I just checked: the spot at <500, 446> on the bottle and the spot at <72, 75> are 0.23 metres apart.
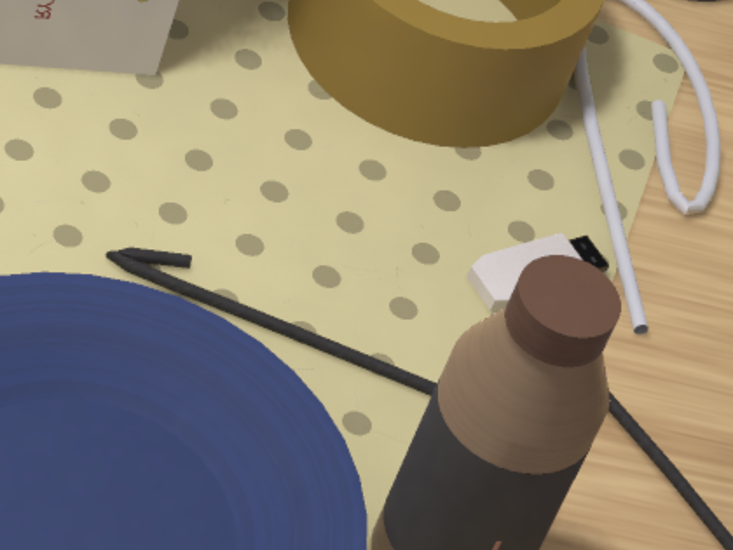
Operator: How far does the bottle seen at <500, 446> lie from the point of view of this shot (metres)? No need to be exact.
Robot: Approximately 0.91 metres
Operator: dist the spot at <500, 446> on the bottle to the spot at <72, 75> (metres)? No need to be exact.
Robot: 0.23 metres
